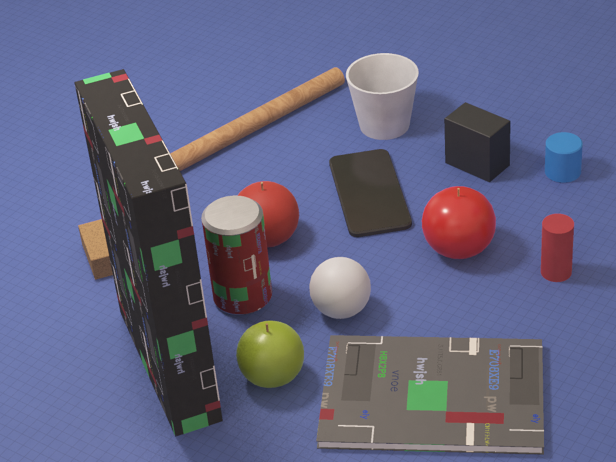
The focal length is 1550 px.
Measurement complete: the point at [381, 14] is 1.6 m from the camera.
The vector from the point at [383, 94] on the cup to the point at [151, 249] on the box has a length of 0.4 m.
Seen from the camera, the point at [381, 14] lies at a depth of 1.6 m.
